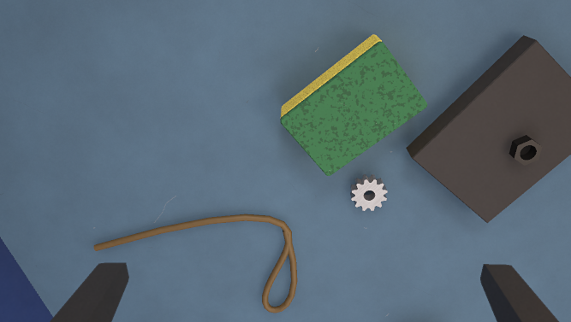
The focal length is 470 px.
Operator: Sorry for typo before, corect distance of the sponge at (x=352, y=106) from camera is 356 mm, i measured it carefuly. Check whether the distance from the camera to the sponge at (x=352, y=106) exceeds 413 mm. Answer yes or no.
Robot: No
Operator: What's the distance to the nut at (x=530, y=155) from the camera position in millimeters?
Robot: 377 mm.
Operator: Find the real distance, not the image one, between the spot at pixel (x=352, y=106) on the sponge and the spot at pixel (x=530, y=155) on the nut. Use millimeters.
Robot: Straight line: 155 mm.
